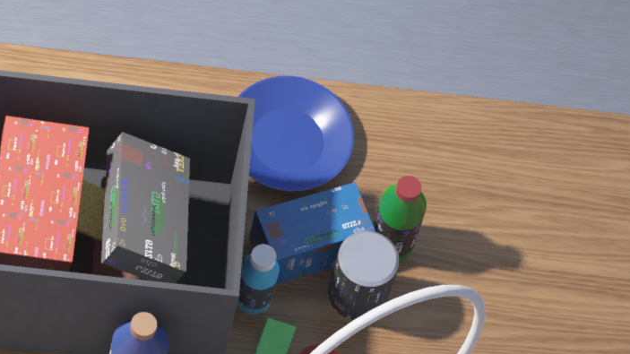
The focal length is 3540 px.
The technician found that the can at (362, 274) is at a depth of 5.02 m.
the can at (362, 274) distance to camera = 5.02 m.
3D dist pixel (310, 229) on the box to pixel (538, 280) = 0.36 m.
